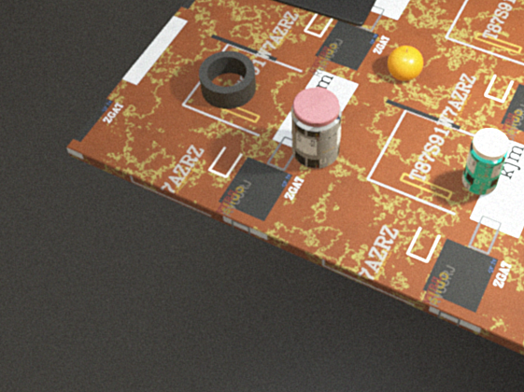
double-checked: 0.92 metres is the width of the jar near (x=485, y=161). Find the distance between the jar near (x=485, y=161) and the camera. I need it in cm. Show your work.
0.92 metres can't be right, so I'll go by the picture.
Actual span ≈ 6.1 cm
Endpoints: (468, 156), (502, 167)
Span in pixels = sqrt((502 - 468)^2 + (167 - 156)^2) = 36 px
Focal length ≈ 860 px
Distance from the camera = focal length * actual span / span in pixels = 860 * 6.1 / 36 = 145.7 cm
